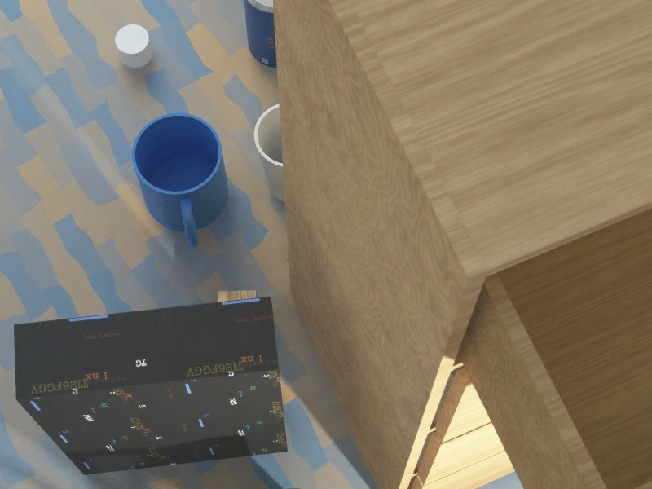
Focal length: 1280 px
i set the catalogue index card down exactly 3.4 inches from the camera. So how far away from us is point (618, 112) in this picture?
24.3 inches
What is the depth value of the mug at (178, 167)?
52.7 inches
